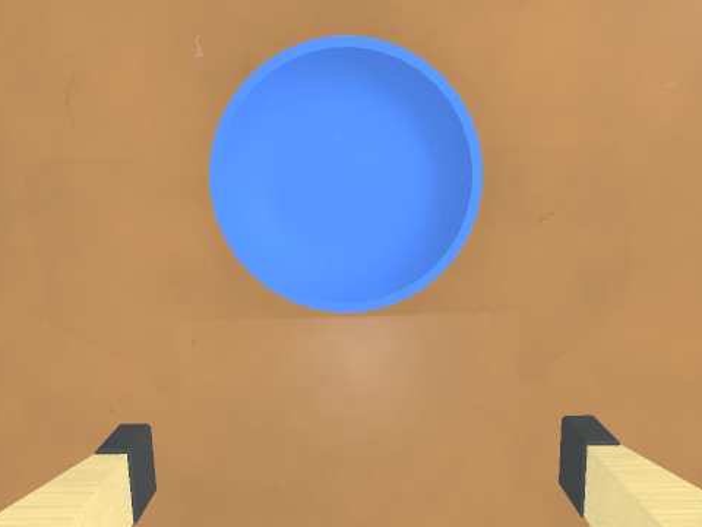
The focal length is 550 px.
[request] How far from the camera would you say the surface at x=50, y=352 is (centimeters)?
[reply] 18 cm
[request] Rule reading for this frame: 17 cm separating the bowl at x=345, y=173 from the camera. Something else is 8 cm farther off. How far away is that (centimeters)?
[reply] 25 cm
